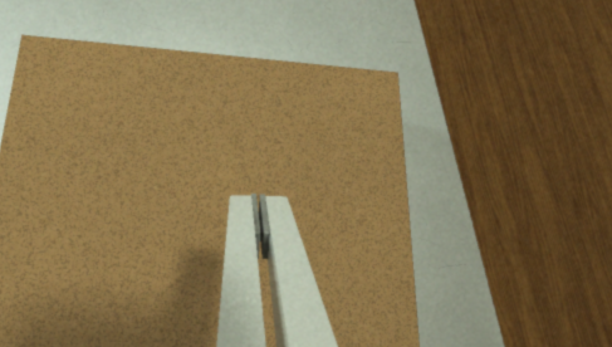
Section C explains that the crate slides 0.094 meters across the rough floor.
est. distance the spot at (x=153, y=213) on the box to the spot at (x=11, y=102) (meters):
0.089
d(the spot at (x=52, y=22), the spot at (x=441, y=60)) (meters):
1.123
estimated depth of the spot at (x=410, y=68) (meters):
0.34
